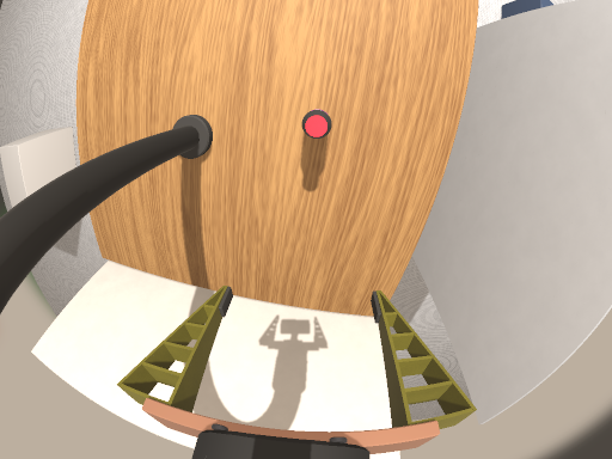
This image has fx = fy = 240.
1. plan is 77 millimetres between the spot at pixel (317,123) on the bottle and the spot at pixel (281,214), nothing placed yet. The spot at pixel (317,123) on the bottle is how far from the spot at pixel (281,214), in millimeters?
Looks like 242 millimetres.
